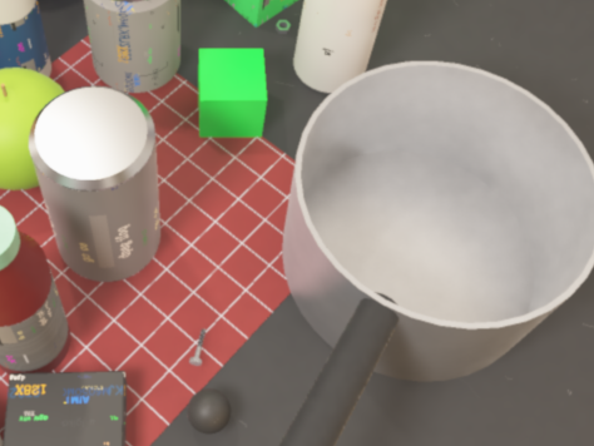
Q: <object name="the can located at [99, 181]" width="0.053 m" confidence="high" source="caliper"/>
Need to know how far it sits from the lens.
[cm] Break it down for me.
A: True span = 5.3 cm (your figure)
Endpoints: (40, 187), (156, 181)
Apparent span = √((156 − 40)² + (187 − 181)²) = 116 px
Focal length ≈ 830 px
Distance = focal length × true span / apparent span = 830 × 5.3 / 116 = 37.9 cm
